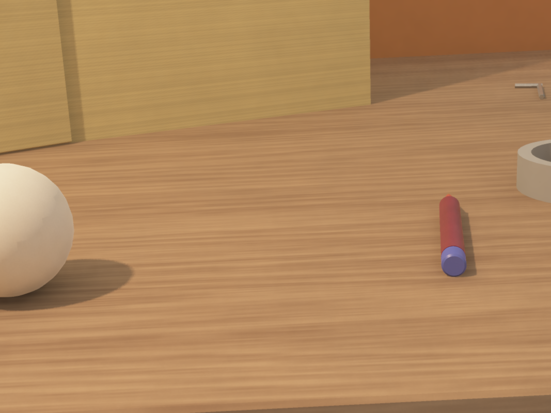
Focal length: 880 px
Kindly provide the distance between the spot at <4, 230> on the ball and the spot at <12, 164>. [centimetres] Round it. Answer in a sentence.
A straight line from the spot at <4, 230> on the ball to the spot at <12, 164> would be 4 centimeters long.
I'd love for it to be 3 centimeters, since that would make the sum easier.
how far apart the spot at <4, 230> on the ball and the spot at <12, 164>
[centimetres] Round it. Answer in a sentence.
As the crow flies, the spot at <4, 230> on the ball to the spot at <12, 164> is 4 centimeters.
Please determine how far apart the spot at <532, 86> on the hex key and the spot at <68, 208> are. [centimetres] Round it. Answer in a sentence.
The straight-line distance between the spot at <532, 86> on the hex key and the spot at <68, 208> is 68 centimeters.
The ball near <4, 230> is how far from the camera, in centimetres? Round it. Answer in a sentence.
The depth at the ball near <4, 230> is 41 centimeters.
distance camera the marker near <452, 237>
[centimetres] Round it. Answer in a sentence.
The marker near <452, 237> sits 46 centimeters from the camera.
